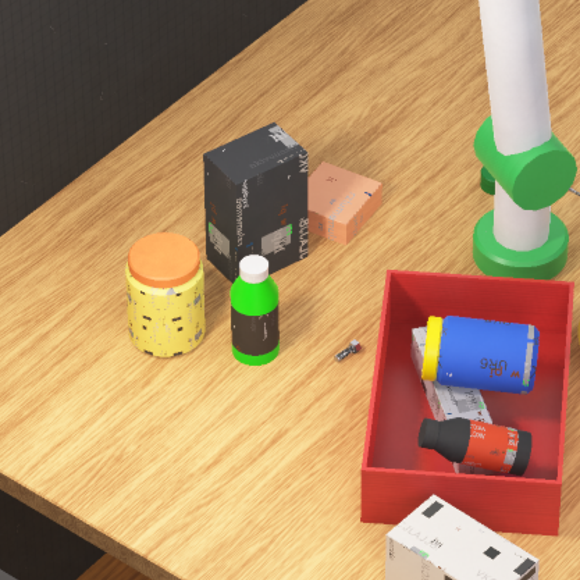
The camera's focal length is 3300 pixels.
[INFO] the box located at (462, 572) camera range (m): 3.2
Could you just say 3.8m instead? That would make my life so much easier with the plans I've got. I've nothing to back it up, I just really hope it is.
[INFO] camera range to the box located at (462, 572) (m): 3.2
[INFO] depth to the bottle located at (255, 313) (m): 3.5
